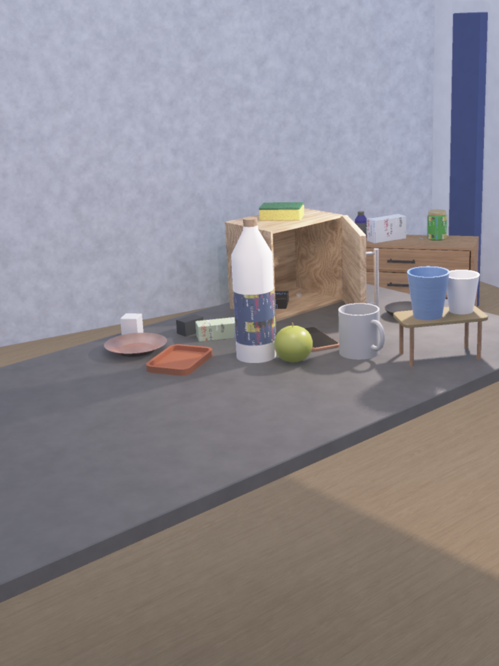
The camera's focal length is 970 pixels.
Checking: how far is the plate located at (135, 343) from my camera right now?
~2.26 metres.
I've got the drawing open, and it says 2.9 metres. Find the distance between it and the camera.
2.9 metres.
